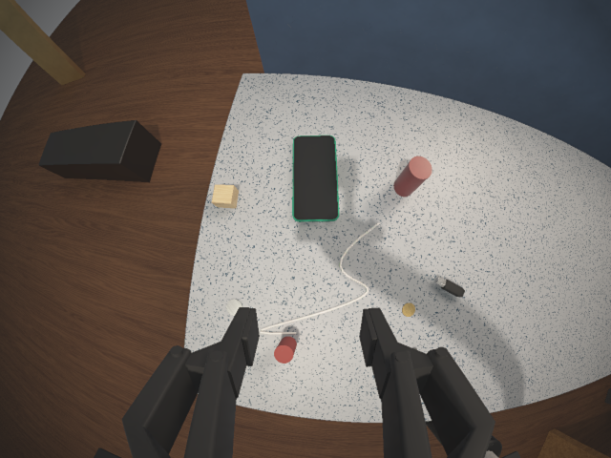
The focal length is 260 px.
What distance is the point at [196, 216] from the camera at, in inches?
46.5 inches
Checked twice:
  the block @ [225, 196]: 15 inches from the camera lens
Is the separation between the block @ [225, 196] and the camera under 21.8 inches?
yes
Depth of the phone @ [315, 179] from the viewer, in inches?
15.8 inches
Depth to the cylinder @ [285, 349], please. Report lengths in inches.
12.3 inches
